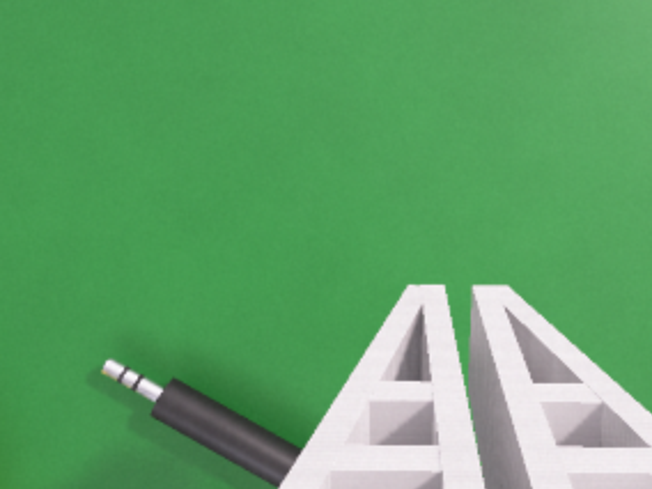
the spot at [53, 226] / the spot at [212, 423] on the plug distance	2 inches.
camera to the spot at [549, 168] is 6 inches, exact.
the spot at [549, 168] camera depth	6 inches.
